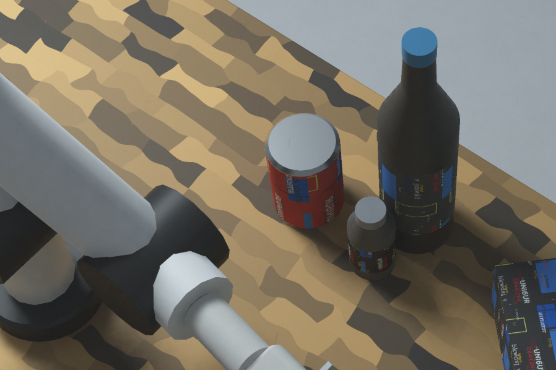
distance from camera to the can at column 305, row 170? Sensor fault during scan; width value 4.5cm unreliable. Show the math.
True span ≈ 7.2 cm
Edge pixels: (268, 173), (342, 168)
Span in the image = √((342 - 268)² + (173 - 168)²) = 74 px
Focal length ≈ 1310 px
Distance from the camera = focal length × true span / span in the image = 1310 × 7.2 / 74 = 127.5 cm
